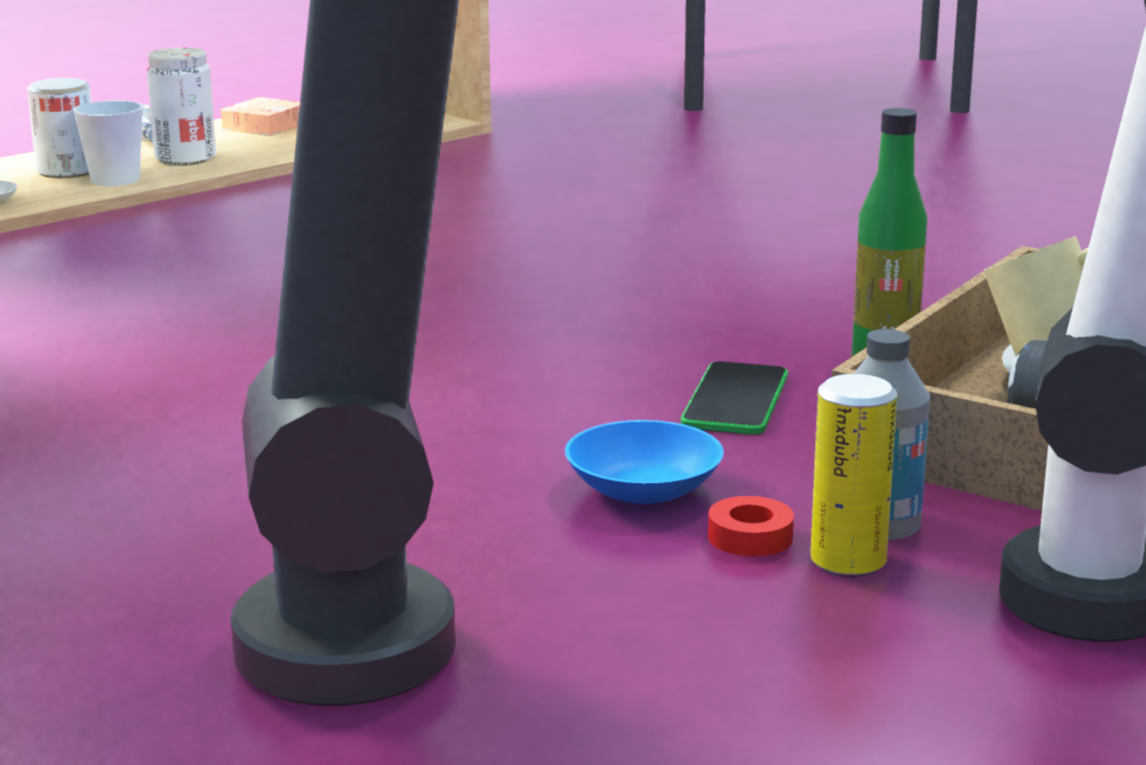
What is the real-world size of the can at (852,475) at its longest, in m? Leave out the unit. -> 0.14
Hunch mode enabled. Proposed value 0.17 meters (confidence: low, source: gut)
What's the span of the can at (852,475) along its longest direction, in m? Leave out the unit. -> 0.14
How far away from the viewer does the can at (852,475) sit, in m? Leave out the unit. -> 1.24
